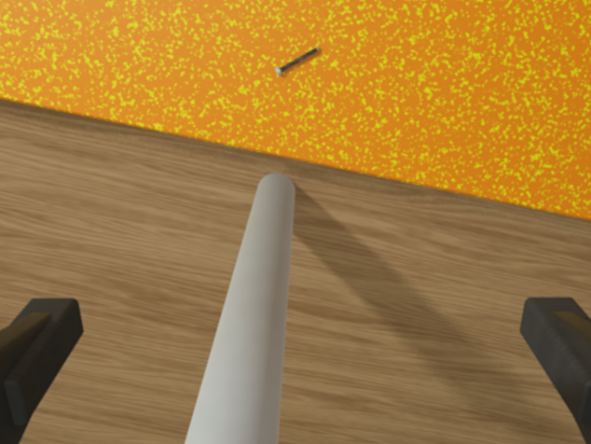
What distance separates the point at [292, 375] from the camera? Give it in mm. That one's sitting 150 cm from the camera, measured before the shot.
1500 mm
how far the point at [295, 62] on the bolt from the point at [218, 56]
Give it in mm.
53 mm
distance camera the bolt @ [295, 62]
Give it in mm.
383 mm
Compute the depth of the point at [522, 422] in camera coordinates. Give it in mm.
1538 mm
